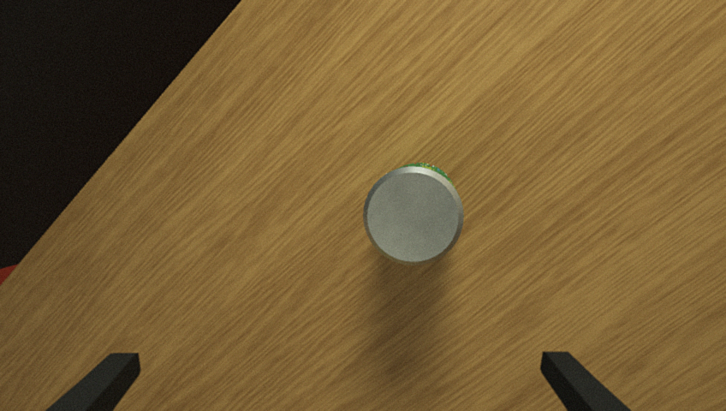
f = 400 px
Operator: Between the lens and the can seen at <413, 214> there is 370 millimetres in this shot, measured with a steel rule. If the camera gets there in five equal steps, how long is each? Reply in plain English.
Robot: That would be 74 millimetres.
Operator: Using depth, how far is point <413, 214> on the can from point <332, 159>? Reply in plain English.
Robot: I get 187 millimetres.
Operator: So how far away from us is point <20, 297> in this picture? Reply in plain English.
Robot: 645 millimetres.
